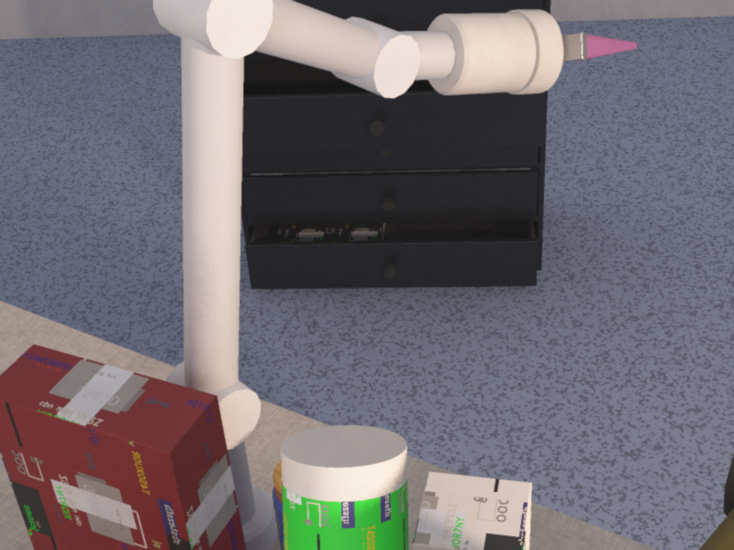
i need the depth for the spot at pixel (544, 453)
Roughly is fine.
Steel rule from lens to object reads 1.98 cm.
That 1.98 cm doesn't fit this picture. I'd estimate 1.98 meters.
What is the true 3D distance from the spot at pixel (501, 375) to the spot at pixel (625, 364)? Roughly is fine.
About 0.24 meters.
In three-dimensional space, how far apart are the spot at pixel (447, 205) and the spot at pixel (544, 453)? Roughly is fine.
About 0.59 meters.
